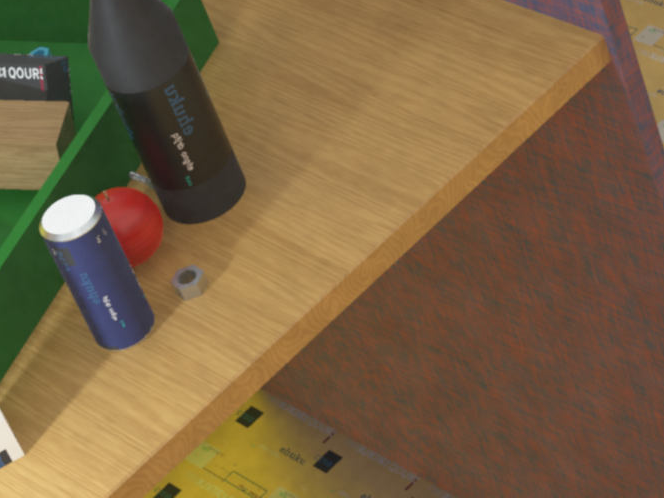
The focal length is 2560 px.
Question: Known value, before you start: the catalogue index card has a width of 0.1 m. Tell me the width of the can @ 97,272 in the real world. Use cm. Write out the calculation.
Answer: Distance from the camera: about 205.7 cm
Endpoints: (68, 287), (126, 258)
Size in pixels = sqrt((126 - 68)^2 + (287 - 258)^2) = 65 px
Physical size = distance from the camera * size in pixels / focal length = 205.7 * 65 / 2560 = 5.2 cm
